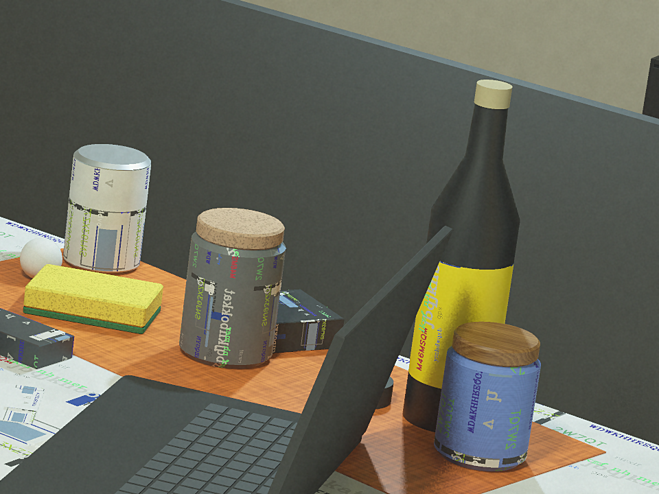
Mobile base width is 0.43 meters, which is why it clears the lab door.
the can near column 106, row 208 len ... 0.12 meters
